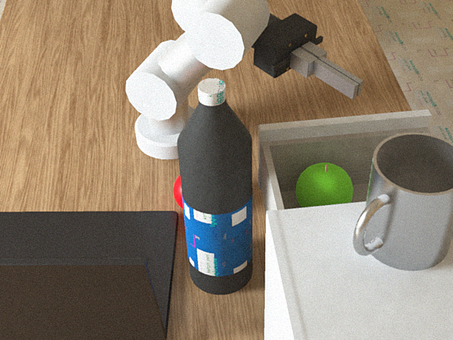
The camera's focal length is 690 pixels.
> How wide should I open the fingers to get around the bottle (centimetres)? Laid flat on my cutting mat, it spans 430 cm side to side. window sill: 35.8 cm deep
It looks closer to 8.5 cm, so I'd double-check that 430 cm.
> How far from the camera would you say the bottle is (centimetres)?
80.1 cm
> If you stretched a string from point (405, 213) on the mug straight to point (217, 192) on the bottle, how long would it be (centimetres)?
25.9 cm
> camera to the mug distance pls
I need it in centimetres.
60.3 cm
